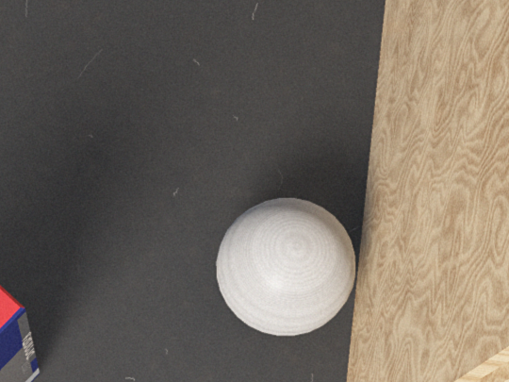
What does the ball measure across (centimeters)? ~3.8cm
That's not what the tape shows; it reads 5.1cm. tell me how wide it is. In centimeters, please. 5.1cm
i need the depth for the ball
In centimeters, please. ~45cm
